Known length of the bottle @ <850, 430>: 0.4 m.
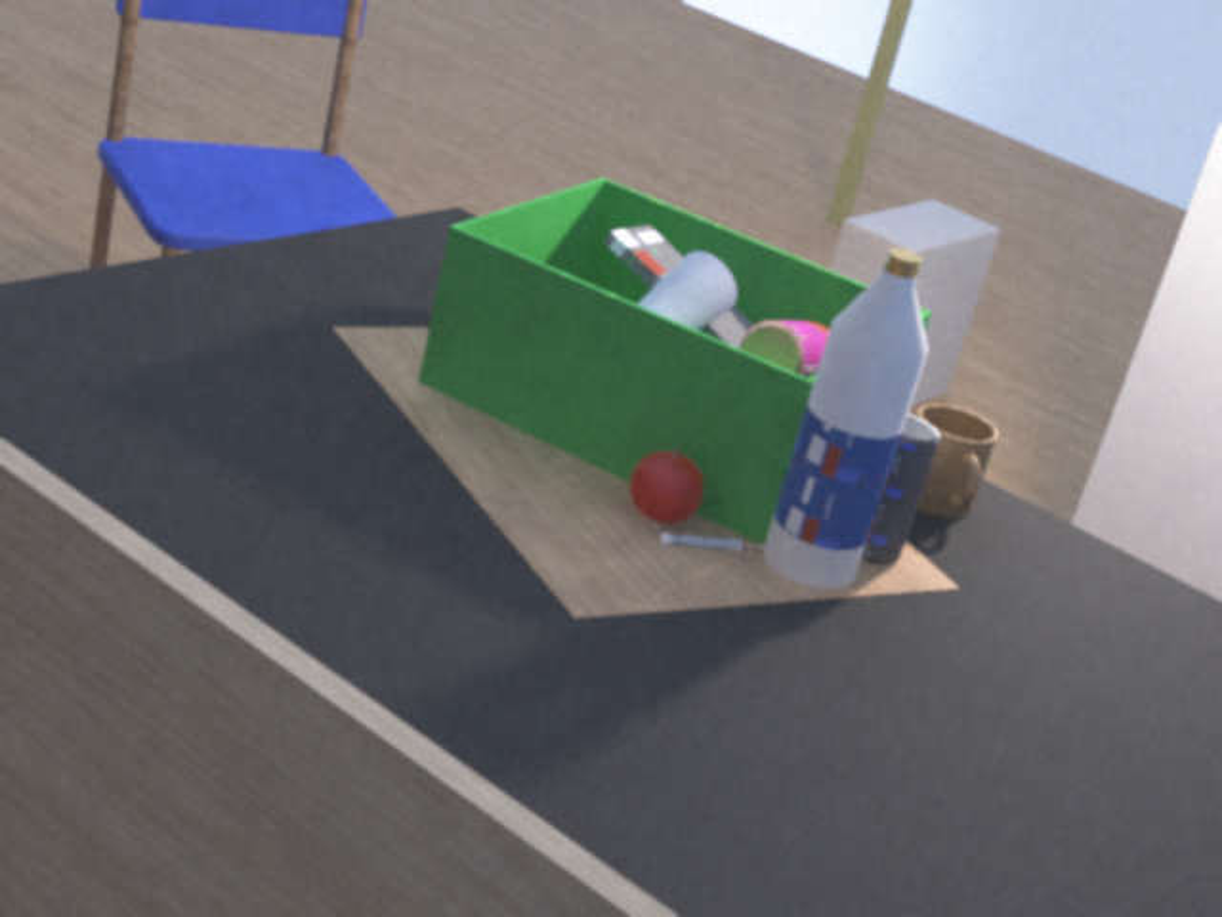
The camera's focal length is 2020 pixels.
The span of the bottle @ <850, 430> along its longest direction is 0.4 m.
